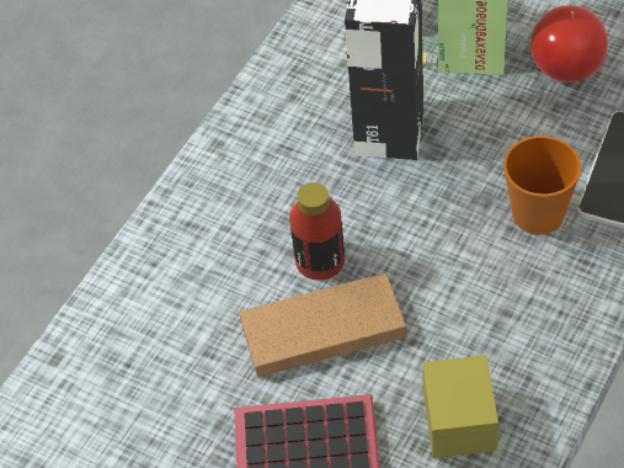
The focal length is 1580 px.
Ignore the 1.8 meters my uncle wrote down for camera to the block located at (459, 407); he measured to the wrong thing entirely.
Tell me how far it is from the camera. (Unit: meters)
Roughly 1.4 meters.
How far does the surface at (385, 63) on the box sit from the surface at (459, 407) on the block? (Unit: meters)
0.4 meters or so.
